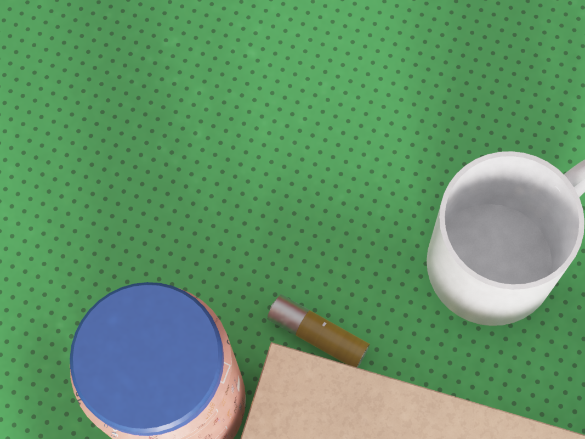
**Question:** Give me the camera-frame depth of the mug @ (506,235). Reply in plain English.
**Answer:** Maybe 81 cm.

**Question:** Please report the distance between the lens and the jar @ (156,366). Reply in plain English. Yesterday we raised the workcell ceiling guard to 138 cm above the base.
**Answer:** About 64.1 cm from the camera.

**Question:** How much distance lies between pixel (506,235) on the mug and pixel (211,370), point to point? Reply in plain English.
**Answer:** About 25.7 cm apart.

